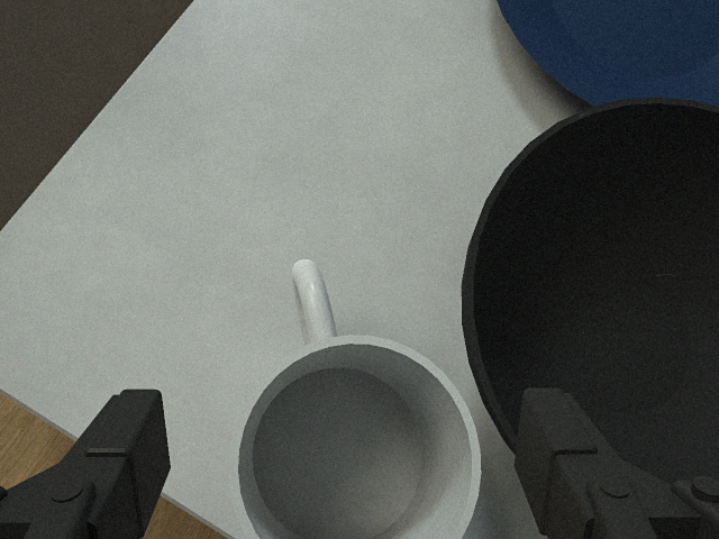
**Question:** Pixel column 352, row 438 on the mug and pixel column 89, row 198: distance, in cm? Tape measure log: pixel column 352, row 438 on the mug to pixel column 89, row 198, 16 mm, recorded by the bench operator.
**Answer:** It looks closer to 16.5 cm, so I'd double-check that 16 mm.

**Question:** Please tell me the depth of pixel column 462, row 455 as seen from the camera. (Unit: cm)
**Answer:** 21.1 cm

